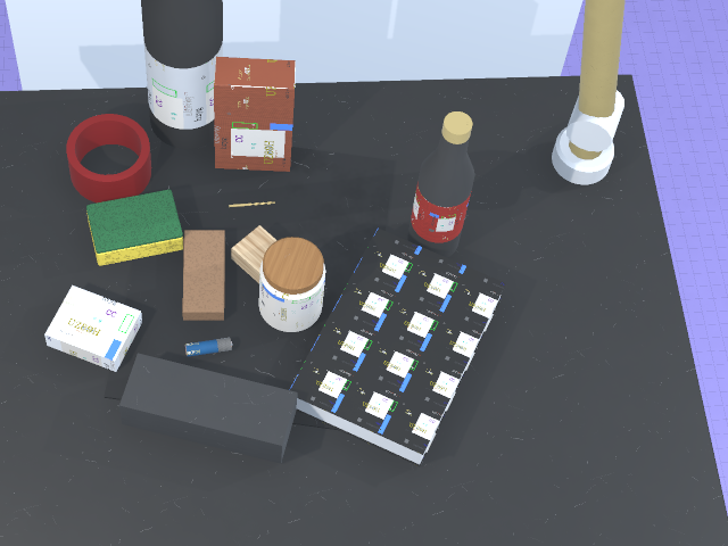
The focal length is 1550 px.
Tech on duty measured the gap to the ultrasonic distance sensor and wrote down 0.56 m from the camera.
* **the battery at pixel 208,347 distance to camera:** 1.7 m
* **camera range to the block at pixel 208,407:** 1.63 m
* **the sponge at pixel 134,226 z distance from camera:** 1.75 m
